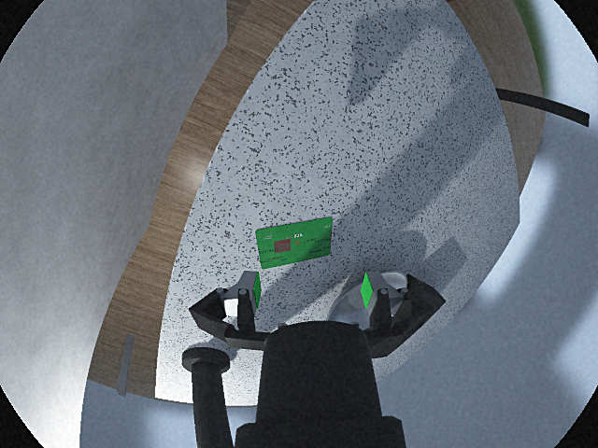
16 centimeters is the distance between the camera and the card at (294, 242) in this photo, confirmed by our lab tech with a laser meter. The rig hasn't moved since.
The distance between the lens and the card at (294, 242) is 16 centimeters.
